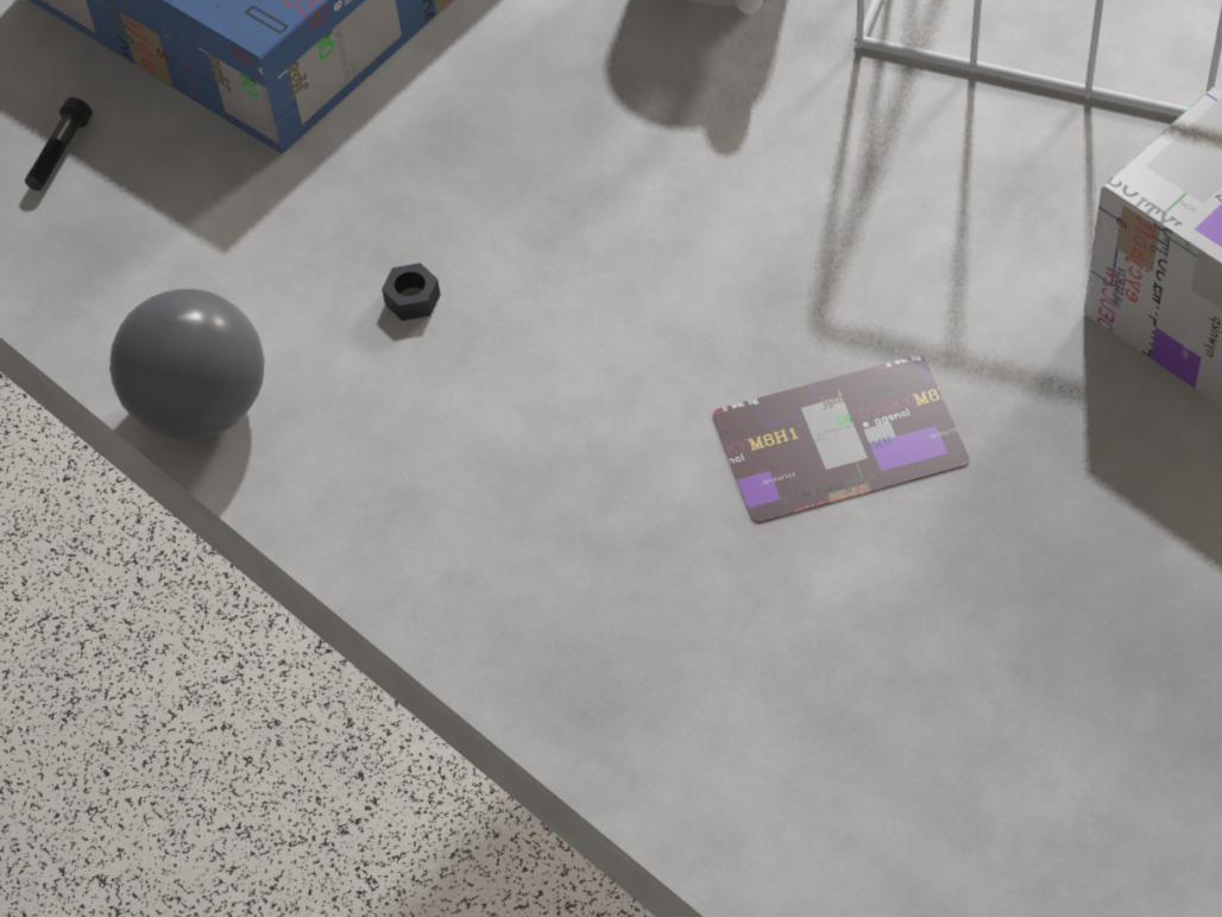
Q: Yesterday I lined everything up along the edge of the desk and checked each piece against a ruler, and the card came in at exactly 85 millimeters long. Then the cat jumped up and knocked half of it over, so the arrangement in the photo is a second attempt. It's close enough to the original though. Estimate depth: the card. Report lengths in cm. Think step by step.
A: Actual size = 8.5 cm (your figure)
Edges: (733, 467), (946, 408)
Size in pixels = √((946 − 733)² + (467 − 408)²) = 221 px
Focal length ≈ 2670 px
Distance = focal length × actual size ÷ size in pixels = 2670 × 8.5 ÷ 221 = 102.7 cm
